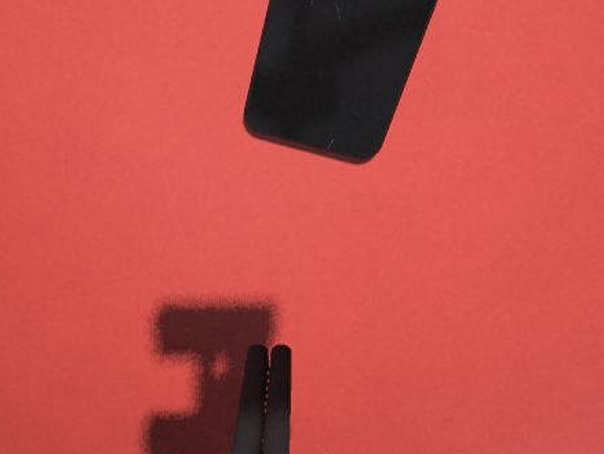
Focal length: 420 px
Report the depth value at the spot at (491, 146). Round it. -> Around 9 inches.
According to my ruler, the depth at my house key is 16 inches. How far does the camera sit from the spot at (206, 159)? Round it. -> Around 9 inches.
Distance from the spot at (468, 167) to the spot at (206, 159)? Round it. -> Around 6 inches.
